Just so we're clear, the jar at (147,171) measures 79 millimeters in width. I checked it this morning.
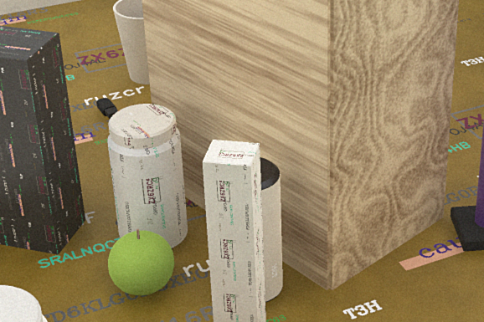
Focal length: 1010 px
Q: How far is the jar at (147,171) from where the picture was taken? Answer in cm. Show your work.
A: True size = 7.9 cm (from the question)
Endpoints: (112, 179), (183, 173)
Apparent size = sqrt((183 - 112)**2 + (179 - 173)**2) = 71 px
Depth = focal length * true size / apparent size = 1010 * 7.9 / 71 = 112.4 cm
